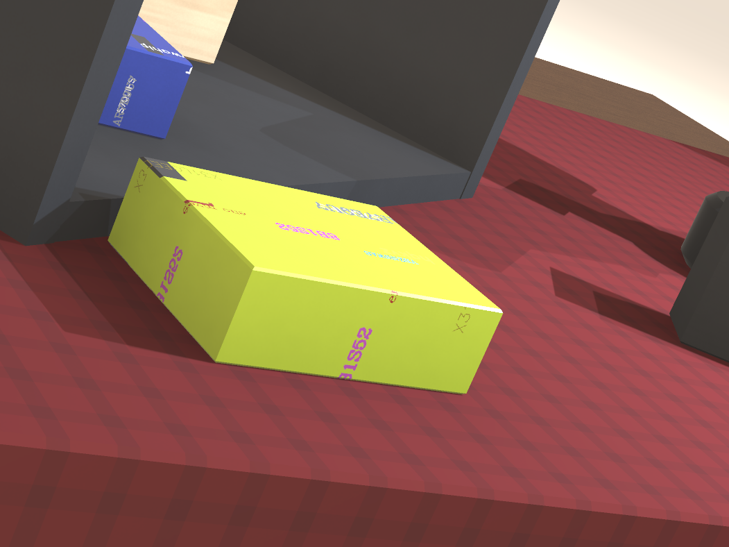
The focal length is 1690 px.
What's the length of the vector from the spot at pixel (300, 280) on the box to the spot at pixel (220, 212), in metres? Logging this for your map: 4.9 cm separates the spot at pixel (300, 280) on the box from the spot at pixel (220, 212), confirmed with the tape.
0.049 m
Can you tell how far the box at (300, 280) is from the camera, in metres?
~0.577 m
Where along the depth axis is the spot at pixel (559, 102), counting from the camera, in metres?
~7.253 m
